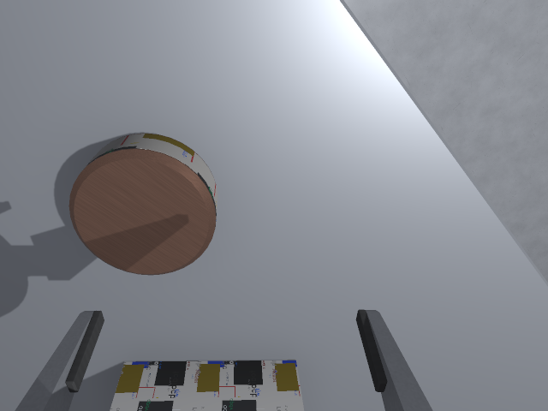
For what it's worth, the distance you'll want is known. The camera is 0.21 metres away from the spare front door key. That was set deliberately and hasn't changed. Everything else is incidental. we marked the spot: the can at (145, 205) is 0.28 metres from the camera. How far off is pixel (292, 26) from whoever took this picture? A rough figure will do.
0.27 metres.
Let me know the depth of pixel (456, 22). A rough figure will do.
1.39 metres.
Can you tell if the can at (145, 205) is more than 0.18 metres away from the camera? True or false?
True.
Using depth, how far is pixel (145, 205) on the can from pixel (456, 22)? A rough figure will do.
1.44 metres.
